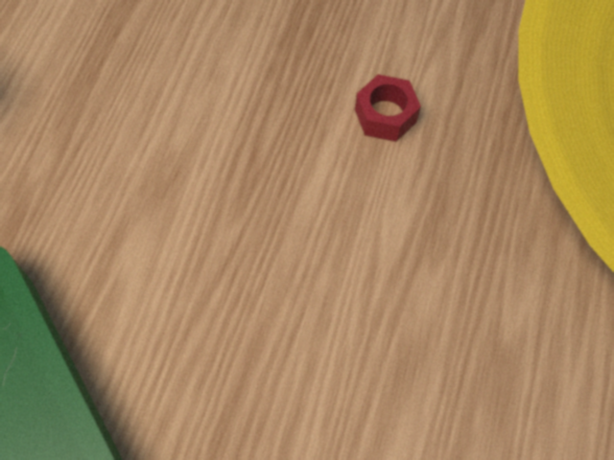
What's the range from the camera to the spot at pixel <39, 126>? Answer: about 26.4 centimetres
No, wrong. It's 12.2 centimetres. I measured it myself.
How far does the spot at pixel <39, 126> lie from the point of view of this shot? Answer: 12.2 centimetres
